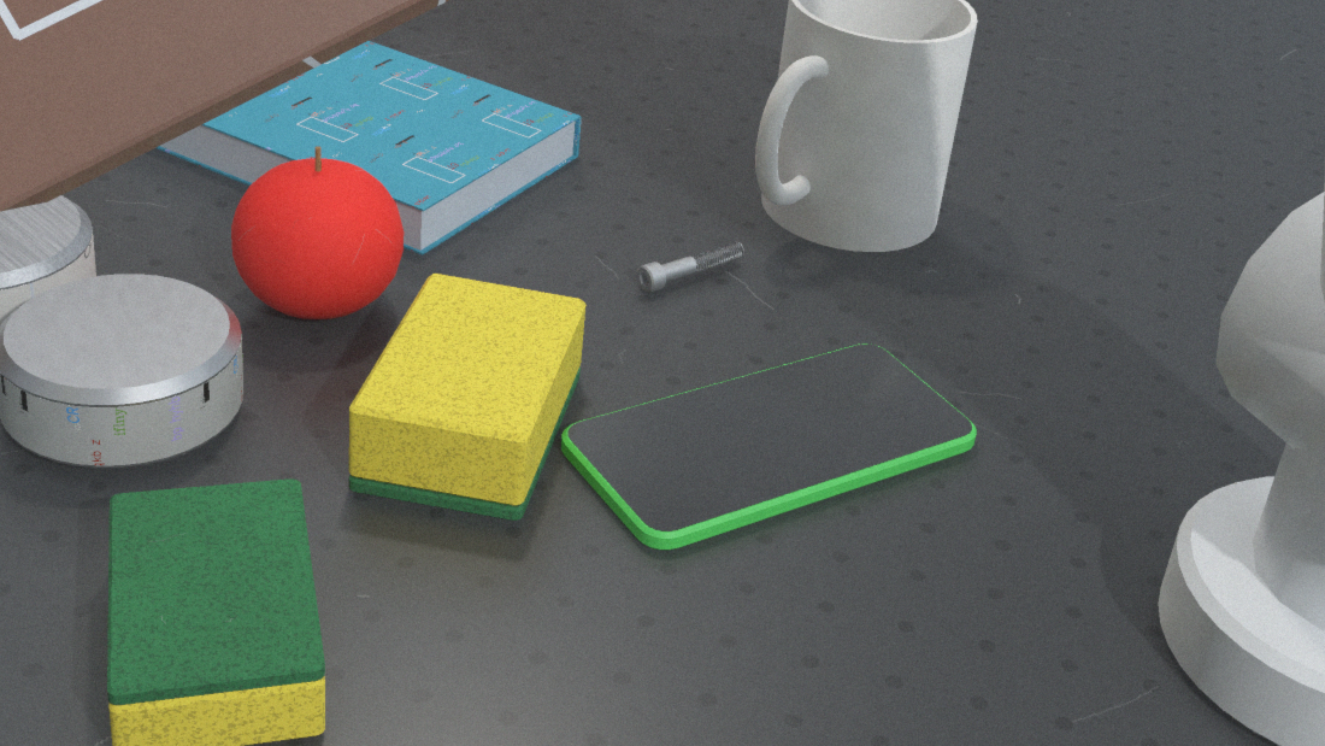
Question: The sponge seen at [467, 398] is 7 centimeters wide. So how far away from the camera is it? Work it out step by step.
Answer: Real span ≈ 7.0 cm (your figure)
Opposite edges: (367, 377), (564, 412)
Apparent span = √((564 − 367)² + (412 − 377)²) = 200 px
Focal length ≈ 1720 px
Distance = focal length × real span / apparent span = 1720 × 7.0 / 200 = 60.2 cm
